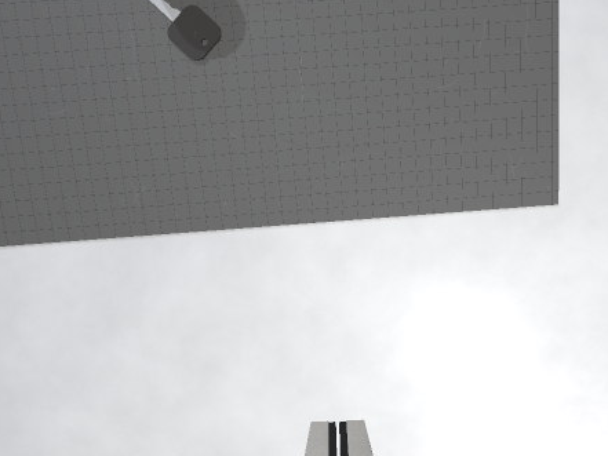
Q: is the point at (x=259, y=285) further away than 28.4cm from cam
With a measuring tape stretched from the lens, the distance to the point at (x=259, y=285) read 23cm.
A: nope
